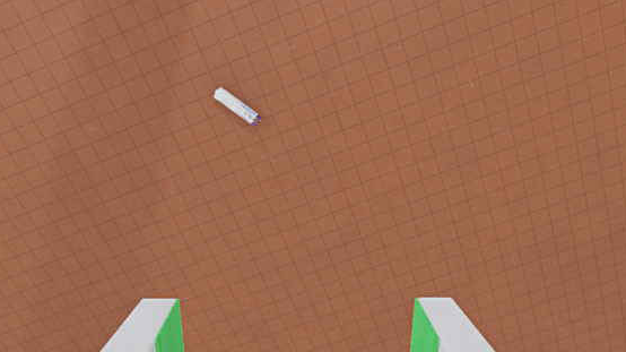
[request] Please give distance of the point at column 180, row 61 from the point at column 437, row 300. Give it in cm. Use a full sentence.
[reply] A straight line from the point at column 180, row 61 to the point at column 437, row 300 would be 28.5 cm long.
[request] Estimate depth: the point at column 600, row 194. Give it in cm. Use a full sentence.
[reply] The range from the camera to the point at column 600, row 194 is 36.6 cm.
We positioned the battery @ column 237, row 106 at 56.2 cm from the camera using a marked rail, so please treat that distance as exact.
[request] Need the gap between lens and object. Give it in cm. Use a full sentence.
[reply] The z-distance from the camera to the battery @ column 237, row 106 is 56.2 cm.
